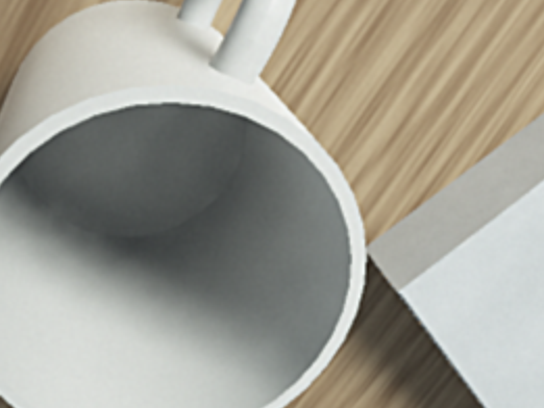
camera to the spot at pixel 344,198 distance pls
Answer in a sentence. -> The camera is separated from the spot at pixel 344,198 by 133 millimeters.
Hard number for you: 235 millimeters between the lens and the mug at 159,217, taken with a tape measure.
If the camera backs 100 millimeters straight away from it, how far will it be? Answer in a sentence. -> That comes to 335 millimeters.
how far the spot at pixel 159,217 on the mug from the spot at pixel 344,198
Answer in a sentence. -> As the crow flies, the spot at pixel 159,217 on the mug to the spot at pixel 344,198 is 115 millimeters.
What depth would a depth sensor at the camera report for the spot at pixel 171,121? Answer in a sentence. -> Seen from the camera, the spot at pixel 171,121 lies at a depth of 222 millimeters.
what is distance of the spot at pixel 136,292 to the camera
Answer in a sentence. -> In camera coordinates, the spot at pixel 136,292 has a depth of 204 millimeters.
